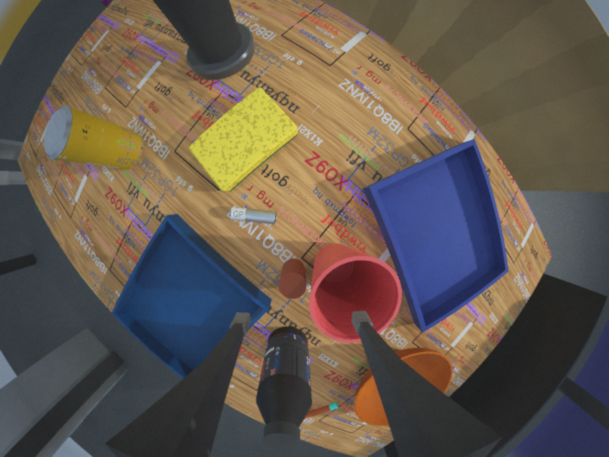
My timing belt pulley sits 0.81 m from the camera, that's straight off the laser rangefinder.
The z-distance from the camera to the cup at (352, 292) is 0.24 m.
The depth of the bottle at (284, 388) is 0.172 m.
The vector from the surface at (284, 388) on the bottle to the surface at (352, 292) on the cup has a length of 0.119 m.
